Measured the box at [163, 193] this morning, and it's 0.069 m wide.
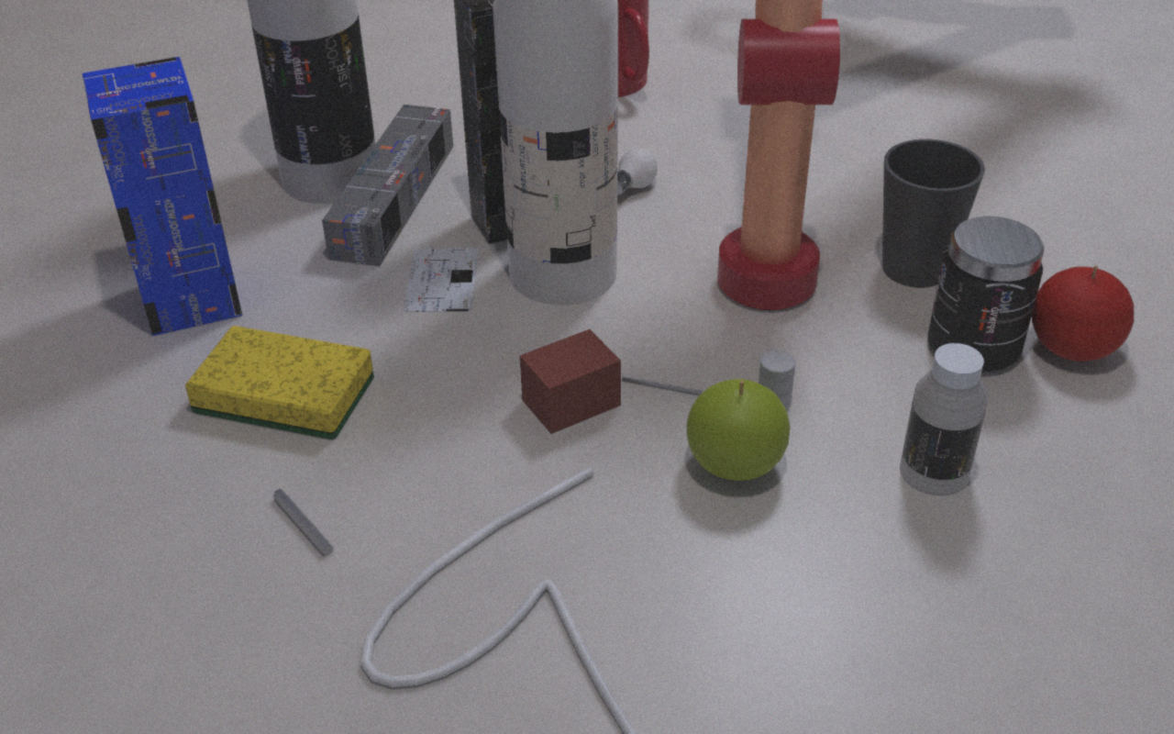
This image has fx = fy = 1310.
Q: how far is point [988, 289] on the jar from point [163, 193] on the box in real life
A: About 0.586 m.
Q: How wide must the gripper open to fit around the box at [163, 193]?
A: 0.069 m.
